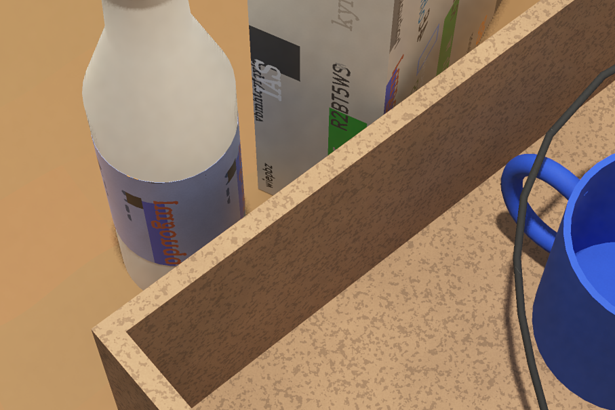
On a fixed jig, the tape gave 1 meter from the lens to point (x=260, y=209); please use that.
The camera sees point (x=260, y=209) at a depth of 1 meter.
